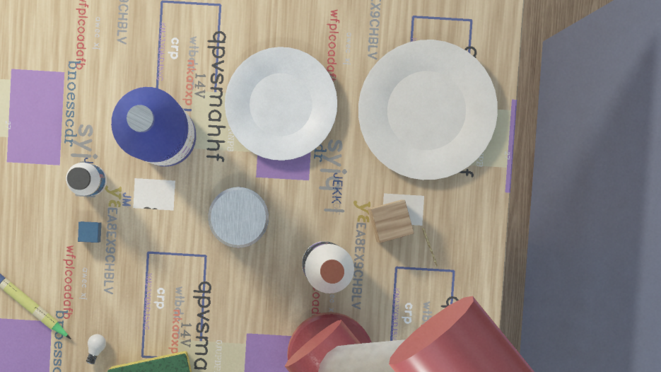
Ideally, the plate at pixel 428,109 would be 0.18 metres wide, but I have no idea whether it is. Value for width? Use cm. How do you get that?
Depth ≈ 150.5 cm
Endpoints: (358, 109), (497, 109)
Size in pixels = 497 − 358 = 139 px
Focal length ≈ 1070 px
True size = depth × size in pixels ÷ focal length = 150.5 × 139 ÷ 1070 = 19.6 cm
